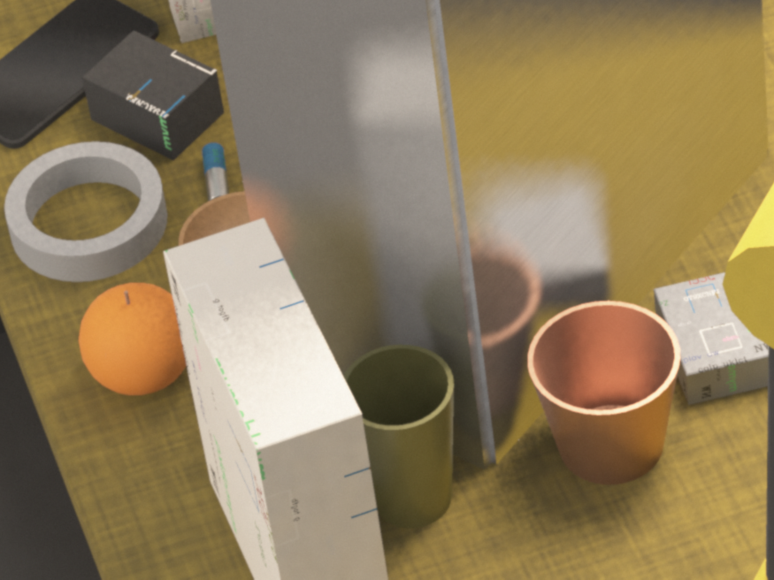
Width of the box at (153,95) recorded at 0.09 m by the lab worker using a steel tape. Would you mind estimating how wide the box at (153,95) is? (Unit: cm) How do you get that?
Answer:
Physical span = 9.0 cm, as given
No estimate is needed, so the answer is 9.0 cm.
